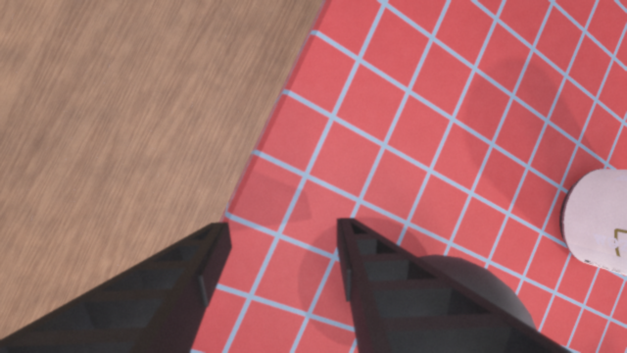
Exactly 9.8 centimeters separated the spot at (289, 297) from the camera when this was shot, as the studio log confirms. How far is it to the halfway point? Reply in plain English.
That would be 4.9 centimeters.
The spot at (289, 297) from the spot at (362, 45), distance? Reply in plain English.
It comes to 9.1 centimeters.
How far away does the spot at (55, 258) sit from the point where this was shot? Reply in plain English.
That's 58.1 centimeters.
